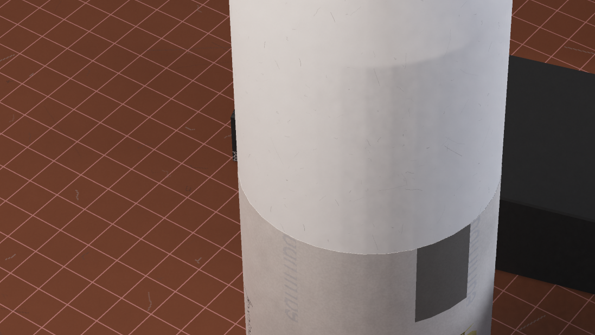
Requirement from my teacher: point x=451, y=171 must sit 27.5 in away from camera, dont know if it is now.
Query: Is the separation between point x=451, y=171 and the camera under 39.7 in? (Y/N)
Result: Y
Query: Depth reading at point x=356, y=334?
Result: about 26.6 in
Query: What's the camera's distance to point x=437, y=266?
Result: about 26 in
